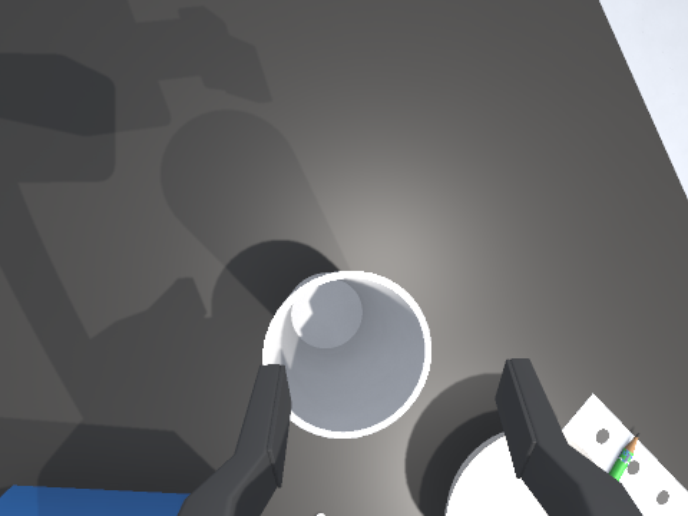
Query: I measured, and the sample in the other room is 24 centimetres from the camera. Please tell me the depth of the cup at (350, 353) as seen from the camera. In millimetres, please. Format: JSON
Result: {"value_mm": 271}
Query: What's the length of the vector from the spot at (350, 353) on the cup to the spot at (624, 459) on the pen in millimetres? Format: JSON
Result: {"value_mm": 227}
